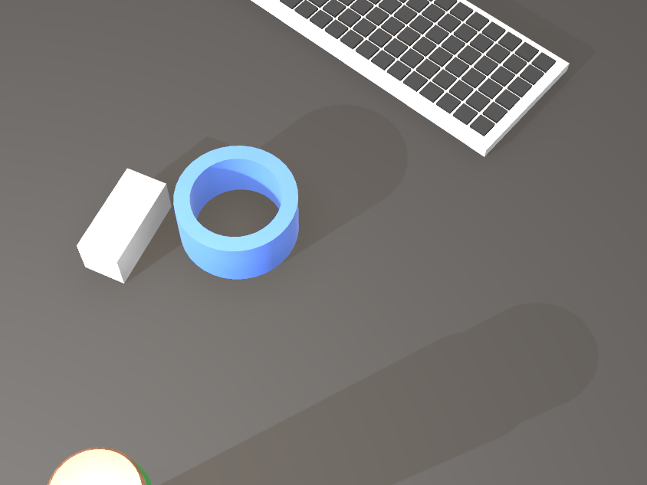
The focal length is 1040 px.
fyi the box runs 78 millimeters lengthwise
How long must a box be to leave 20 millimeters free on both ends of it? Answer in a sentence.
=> It works out to 118 millimeters.
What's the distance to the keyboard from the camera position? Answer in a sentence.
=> Along the camera's viewing axis, the keyboard is 843 millimeters out.
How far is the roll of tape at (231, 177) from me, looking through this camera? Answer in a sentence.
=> Relative to the camera, the roll of tape at (231, 177) sits at a depth of 769 millimeters.
